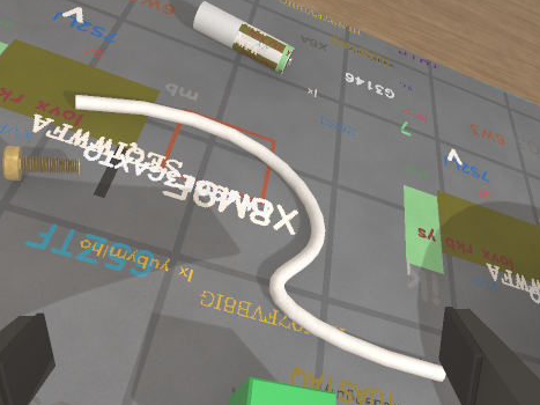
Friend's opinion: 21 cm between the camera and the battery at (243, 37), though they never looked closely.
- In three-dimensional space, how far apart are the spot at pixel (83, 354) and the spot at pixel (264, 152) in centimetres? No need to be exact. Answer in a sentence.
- As the crow flies, the spot at pixel (83, 354) to the spot at pixel (264, 152) is 11 cm.
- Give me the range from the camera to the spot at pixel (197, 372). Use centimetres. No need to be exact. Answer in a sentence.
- The spot at pixel (197, 372) sits 15 cm from the camera.
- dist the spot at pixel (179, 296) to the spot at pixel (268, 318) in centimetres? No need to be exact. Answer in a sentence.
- The distance from the spot at pixel (179, 296) to the spot at pixel (268, 318) is 3 cm.
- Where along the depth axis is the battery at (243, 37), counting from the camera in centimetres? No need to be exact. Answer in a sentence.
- The distance between the lens and the battery at (243, 37) is 23 cm.
